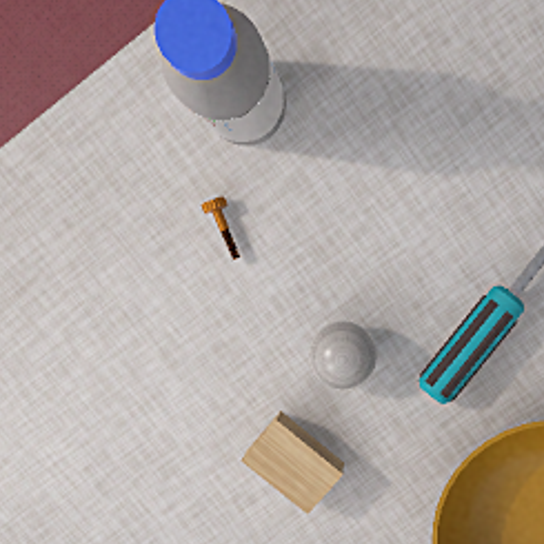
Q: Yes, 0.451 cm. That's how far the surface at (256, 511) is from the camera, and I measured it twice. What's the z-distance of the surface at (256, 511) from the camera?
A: That 0.451 cm doesn't fit this picture. I'd estimate 0.451 m.
